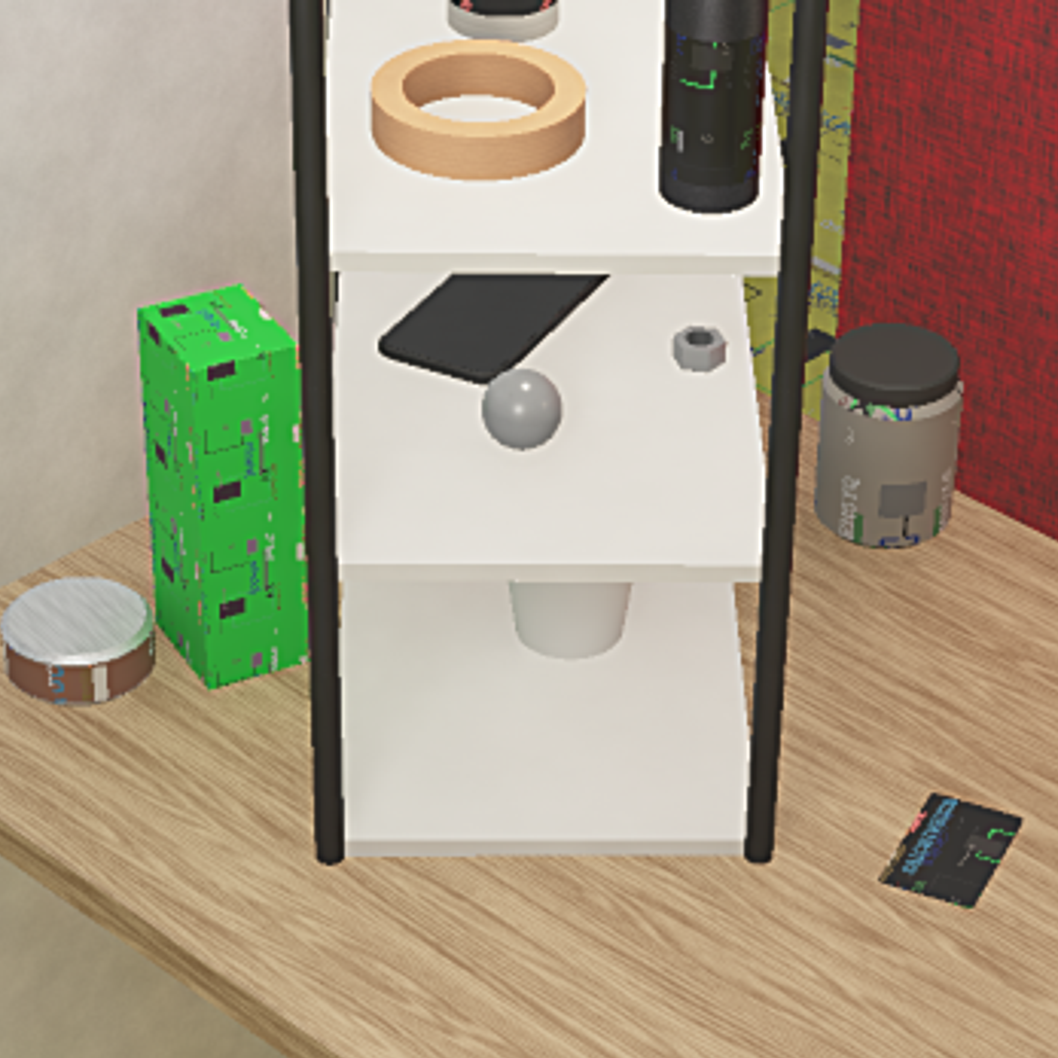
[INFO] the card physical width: 0.05 metres.
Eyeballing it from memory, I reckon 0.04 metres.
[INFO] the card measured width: 0.05 metres.
